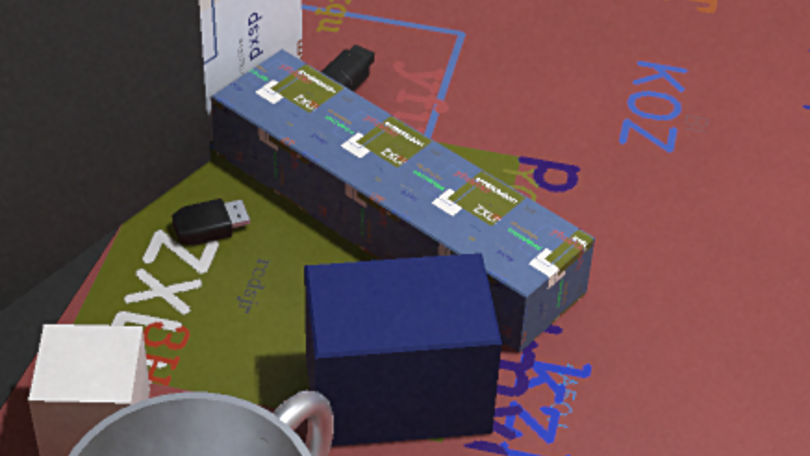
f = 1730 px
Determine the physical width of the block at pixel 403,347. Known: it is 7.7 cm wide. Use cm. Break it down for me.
Real size: about 7.7 cm, as given
No estimate is needed, so the answer is 7.7 cm.
